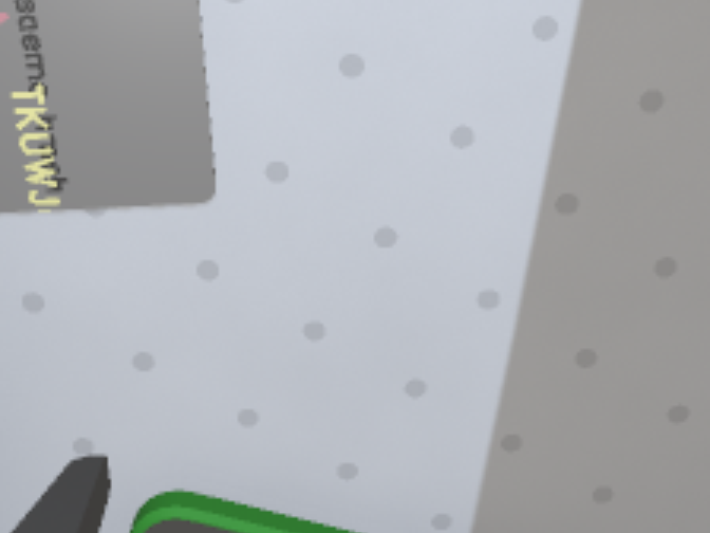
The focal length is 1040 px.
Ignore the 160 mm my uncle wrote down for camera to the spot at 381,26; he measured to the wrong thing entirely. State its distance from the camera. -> 184 mm
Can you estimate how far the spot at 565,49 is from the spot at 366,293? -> 62 mm
